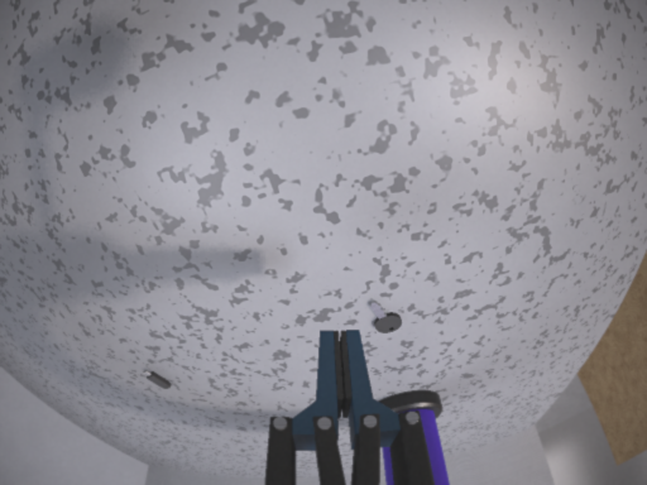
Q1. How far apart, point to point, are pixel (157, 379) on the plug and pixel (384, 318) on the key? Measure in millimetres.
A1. 249

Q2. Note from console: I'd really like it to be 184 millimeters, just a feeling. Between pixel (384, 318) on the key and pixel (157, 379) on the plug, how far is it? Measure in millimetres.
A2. 249

